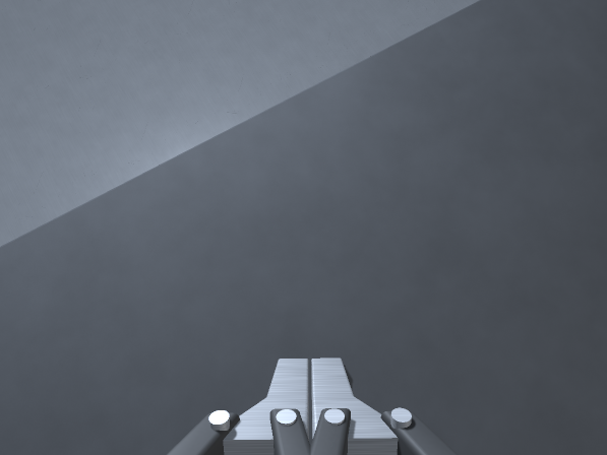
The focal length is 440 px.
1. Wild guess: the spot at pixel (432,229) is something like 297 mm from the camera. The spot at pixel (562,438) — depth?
334 mm from the camera.
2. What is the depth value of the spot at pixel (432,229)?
Around 373 mm.
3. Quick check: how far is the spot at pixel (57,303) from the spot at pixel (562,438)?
About 405 mm, straight-line.
